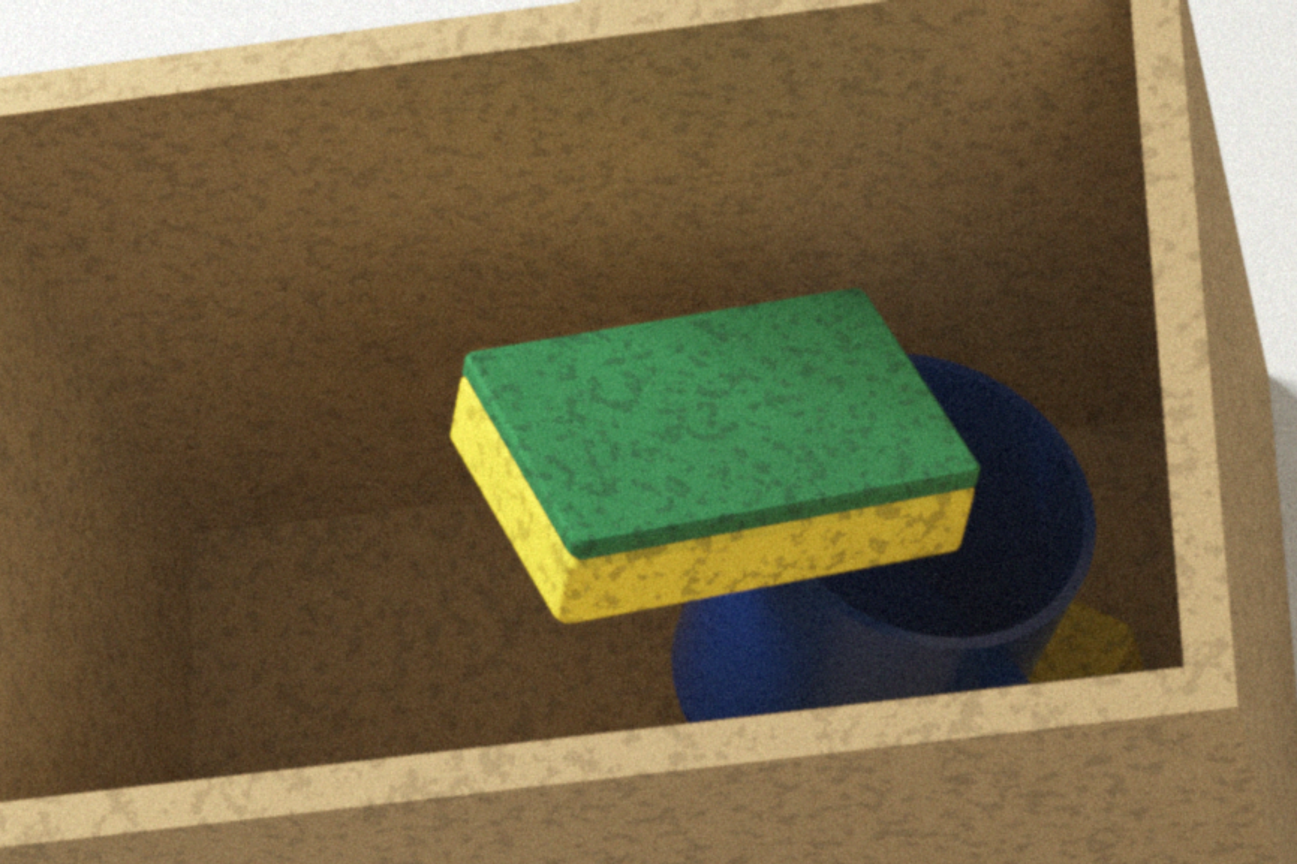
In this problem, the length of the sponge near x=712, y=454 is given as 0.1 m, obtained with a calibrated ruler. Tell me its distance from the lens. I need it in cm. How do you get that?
Physical size = 10.0 cm, as given
Endpoints: (486, 494), (941, 408)
Apparent size = √((941 - 486)² + (494 - 408)²) = 463 px
Focal length ≈ 6120 px
Distance = focal length × physical size / apparent size = 6120 × 10.0 / 463 = 132.2 cm
